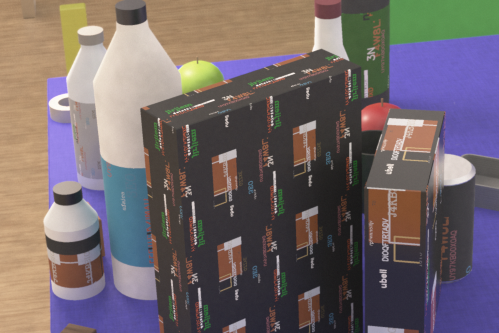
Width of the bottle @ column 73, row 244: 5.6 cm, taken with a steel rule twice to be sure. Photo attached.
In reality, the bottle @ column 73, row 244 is 5.6 cm wide.
